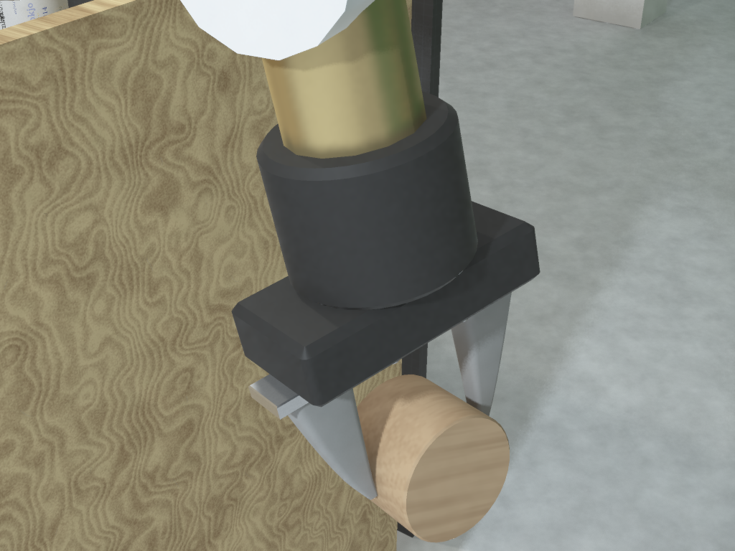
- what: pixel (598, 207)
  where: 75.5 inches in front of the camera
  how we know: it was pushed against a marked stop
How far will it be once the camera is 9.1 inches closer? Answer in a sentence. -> That would be 66.4 inches.
